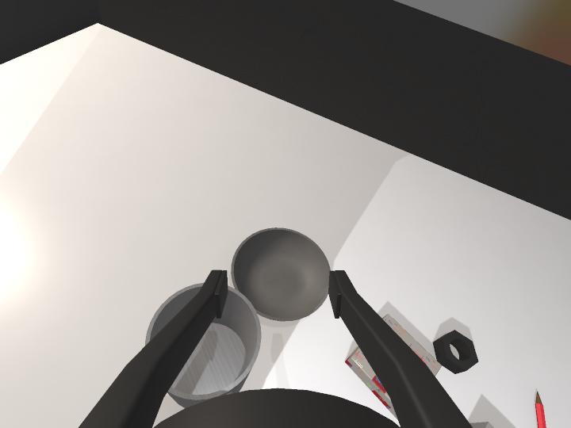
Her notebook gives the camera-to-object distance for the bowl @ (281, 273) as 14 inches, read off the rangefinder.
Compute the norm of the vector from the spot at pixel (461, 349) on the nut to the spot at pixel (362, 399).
5.1 inches
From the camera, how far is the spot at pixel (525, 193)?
71.2 inches
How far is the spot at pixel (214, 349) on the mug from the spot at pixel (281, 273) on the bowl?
4.2 inches
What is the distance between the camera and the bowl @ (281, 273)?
14 inches
